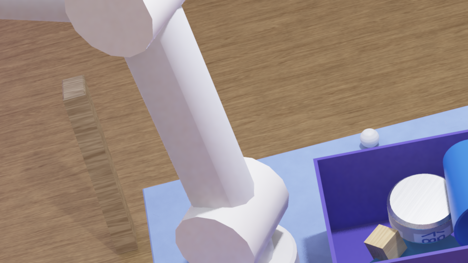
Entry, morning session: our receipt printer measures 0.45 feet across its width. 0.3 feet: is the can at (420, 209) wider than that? no
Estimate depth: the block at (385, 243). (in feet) 4.2 feet
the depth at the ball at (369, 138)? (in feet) 4.9 feet
